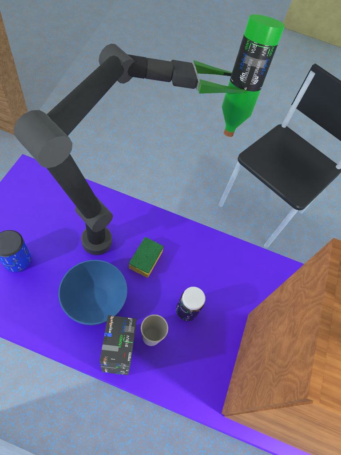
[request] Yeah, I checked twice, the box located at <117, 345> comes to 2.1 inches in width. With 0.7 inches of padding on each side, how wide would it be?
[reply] 3.5 inches
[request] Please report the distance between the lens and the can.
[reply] 29.9 inches
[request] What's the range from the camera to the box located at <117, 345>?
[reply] 25.7 inches
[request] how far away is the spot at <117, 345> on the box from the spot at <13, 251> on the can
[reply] 11.9 inches
